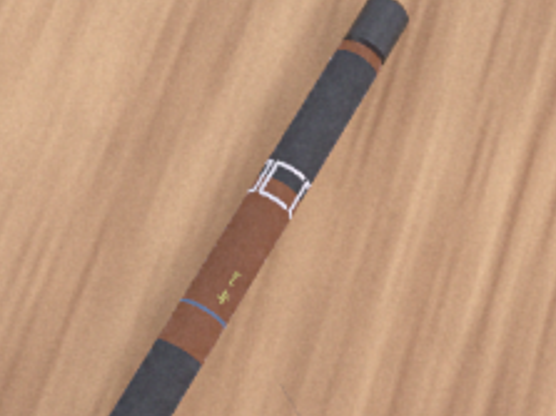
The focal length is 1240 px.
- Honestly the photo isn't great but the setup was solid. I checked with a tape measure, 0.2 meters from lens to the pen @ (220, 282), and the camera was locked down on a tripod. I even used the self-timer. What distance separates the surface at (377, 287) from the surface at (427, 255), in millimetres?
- 11 millimeters
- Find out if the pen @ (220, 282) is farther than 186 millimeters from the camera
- yep
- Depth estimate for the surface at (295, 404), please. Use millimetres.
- 205 millimeters
